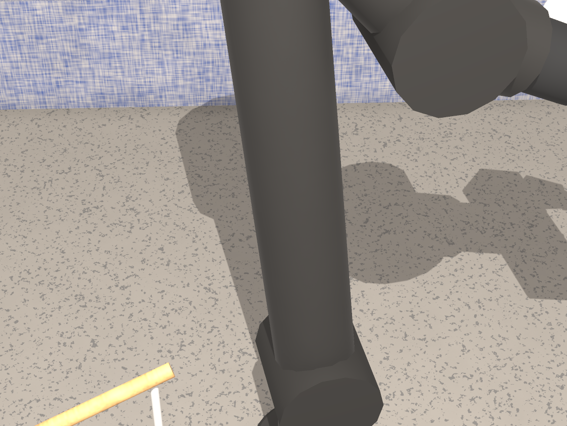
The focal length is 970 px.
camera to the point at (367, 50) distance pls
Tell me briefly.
The point at (367, 50) sits about 52.8 inches away.
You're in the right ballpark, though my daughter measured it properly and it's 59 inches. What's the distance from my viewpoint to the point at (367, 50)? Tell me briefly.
Depth: 59 inches.
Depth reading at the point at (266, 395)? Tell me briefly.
That's 42.9 inches.
